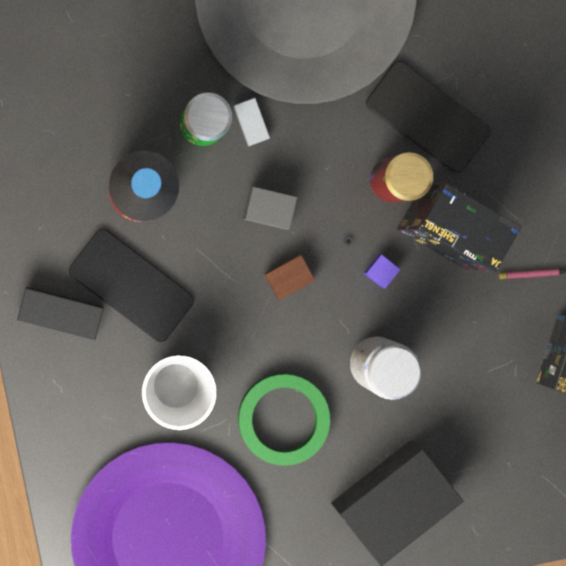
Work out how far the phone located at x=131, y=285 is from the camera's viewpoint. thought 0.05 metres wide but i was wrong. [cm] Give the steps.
Actual size ≈ 6.7 cm
Edge pixels: (114, 308), (148, 262)
Size in pixels = √((148 - 114)² + (308 - 262)²) = 57 px
Focal length ≈ 1920 px
Distance = focal length · actual size / size in pixels = 1920 · 6.7 / 57 = 225.7 cm
